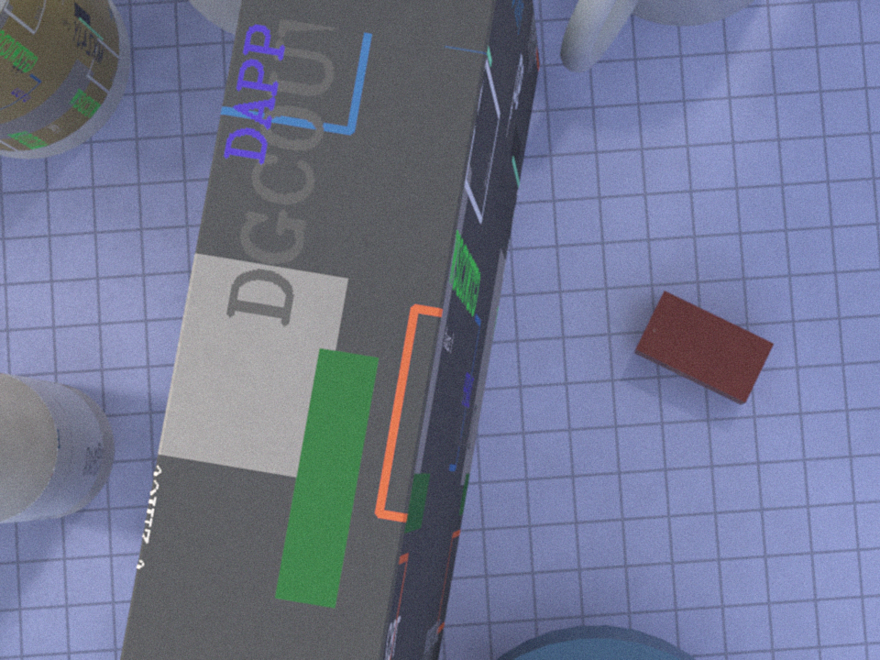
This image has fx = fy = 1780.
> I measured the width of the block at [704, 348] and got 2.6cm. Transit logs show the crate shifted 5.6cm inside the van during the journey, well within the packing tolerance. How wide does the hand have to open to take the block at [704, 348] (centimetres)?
2.6
